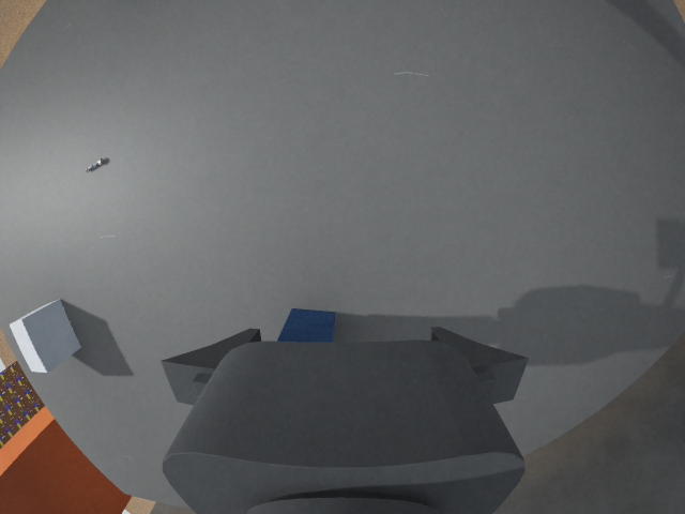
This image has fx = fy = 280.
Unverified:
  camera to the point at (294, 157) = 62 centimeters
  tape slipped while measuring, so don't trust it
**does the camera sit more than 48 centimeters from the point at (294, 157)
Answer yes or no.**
No.

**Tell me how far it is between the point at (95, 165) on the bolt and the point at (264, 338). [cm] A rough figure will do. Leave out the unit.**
18

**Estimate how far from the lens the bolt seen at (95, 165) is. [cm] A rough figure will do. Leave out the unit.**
15

